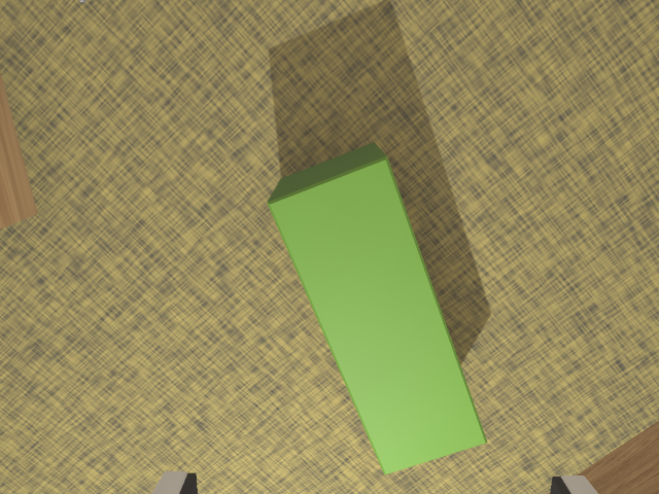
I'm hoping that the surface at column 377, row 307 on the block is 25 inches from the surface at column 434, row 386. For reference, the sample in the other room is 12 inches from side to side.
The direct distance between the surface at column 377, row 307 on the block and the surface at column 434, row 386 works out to 2 inches.
